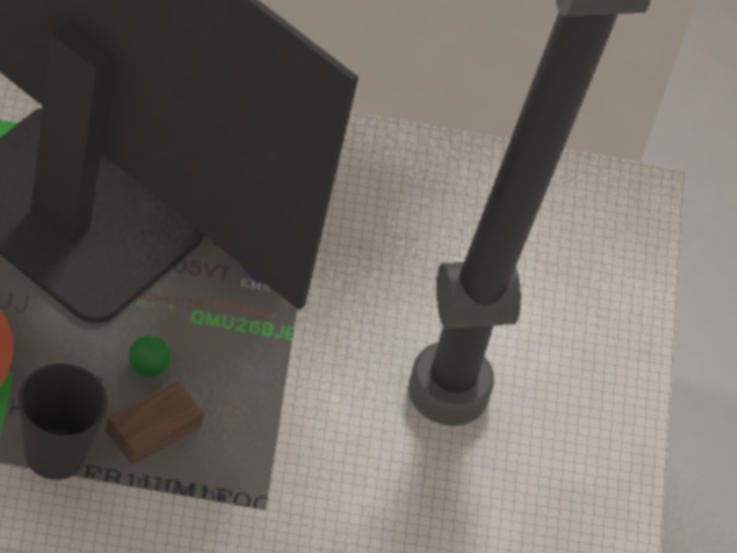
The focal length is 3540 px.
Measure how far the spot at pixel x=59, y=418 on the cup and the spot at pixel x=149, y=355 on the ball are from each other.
About 0.3 ft.
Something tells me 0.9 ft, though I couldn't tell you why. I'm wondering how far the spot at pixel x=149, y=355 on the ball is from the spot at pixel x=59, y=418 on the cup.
About 0.3 ft.
